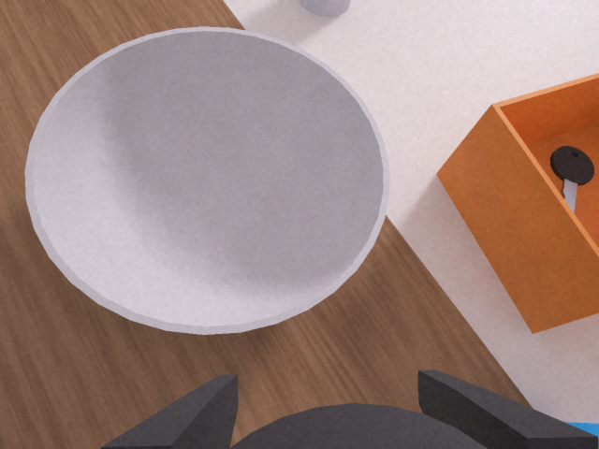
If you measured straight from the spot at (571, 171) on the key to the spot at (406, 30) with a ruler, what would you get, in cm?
14.7 cm
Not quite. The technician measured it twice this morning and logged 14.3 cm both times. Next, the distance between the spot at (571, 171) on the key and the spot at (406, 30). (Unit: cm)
14.3 cm
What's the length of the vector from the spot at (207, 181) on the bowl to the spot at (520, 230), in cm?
15.9 cm
